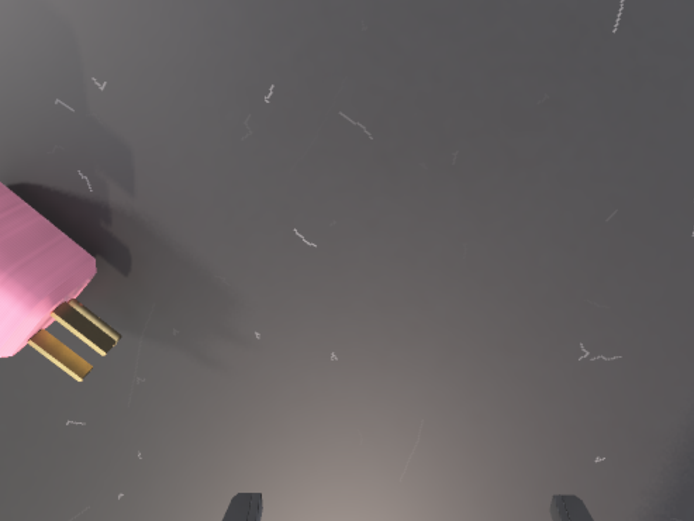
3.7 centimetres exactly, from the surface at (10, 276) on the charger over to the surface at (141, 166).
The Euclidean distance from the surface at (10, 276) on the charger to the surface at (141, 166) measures 3.7 centimetres.
